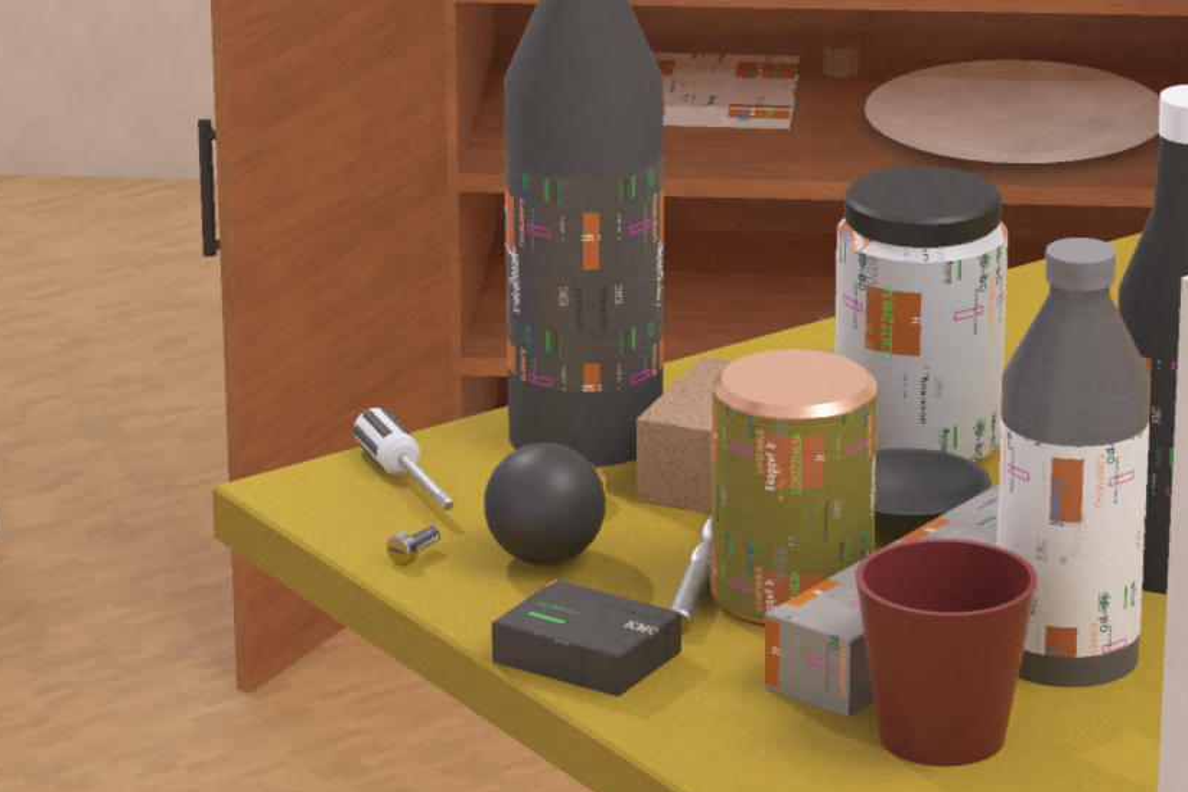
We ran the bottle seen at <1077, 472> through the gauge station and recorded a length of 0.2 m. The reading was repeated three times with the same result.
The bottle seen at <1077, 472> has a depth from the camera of 2.18 m.
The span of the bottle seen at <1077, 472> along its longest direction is 0.2 m.
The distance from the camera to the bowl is 2.41 m.
